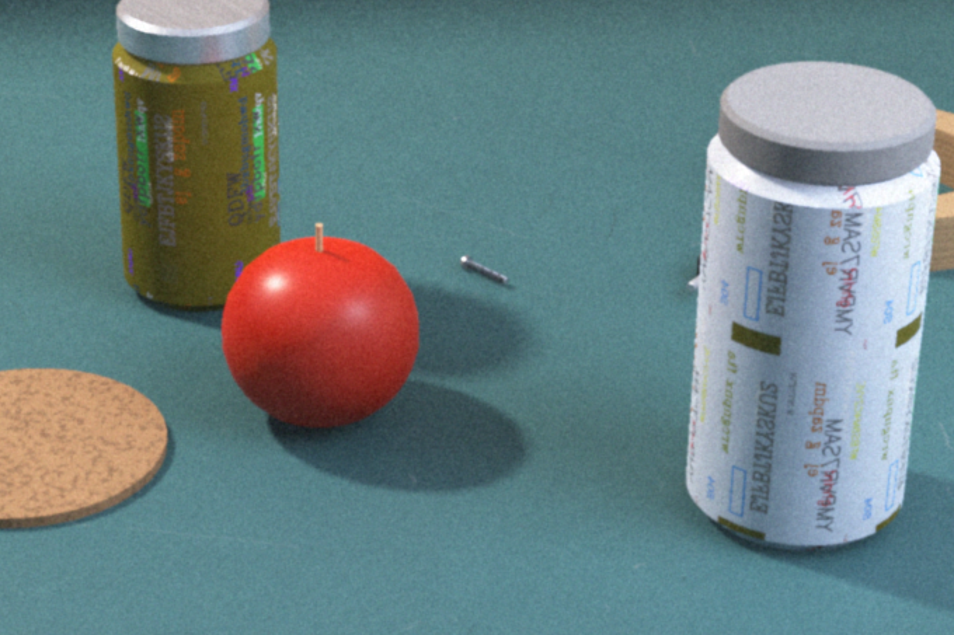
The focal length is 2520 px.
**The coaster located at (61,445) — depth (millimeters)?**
894 mm

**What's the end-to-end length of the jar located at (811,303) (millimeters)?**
161 mm

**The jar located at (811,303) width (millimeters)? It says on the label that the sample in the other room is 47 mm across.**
71 mm

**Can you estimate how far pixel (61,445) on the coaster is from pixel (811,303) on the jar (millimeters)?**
273 mm

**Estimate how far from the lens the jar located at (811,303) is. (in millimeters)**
790 mm

